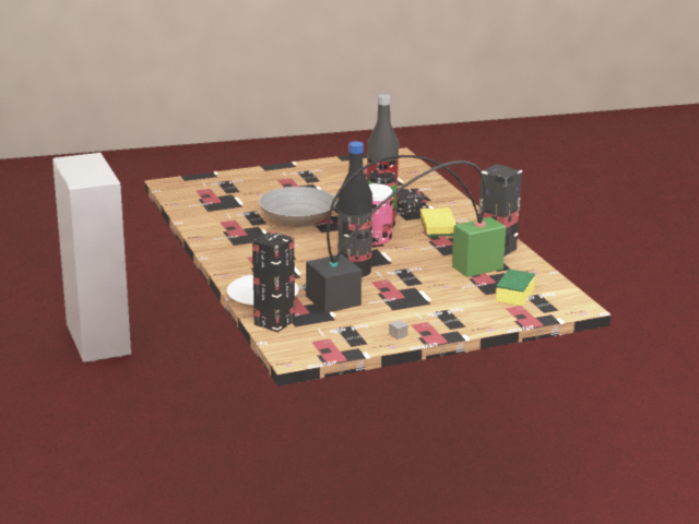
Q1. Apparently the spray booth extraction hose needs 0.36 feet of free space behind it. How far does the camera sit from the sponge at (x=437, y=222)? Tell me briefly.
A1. About 10.8 feet.

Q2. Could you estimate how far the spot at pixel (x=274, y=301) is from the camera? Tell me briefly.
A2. That's 9.2 feet.

